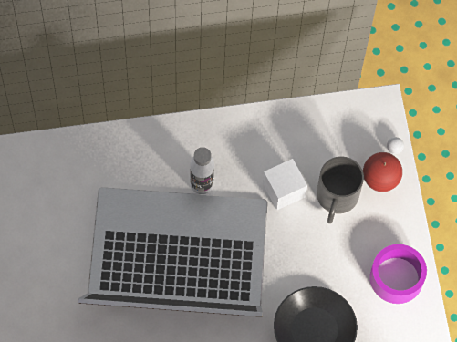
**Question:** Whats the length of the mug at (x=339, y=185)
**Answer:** ~12 centimetres.

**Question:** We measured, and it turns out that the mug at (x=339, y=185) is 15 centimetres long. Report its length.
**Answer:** 15 centimetres.

